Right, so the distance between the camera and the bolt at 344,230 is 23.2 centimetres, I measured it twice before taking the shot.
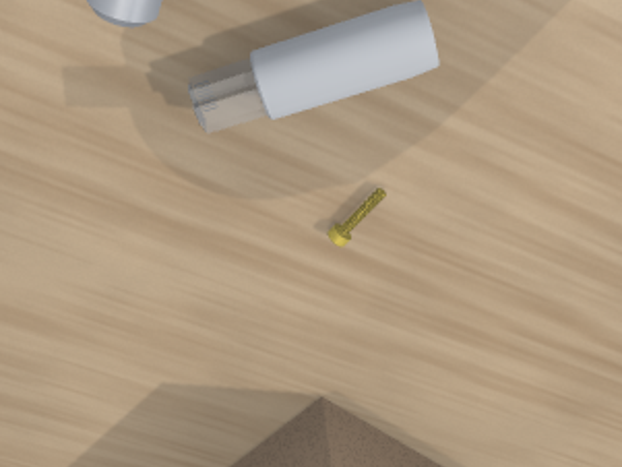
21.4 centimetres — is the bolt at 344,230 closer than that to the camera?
No
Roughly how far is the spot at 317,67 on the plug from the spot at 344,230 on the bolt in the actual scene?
5.7 centimetres
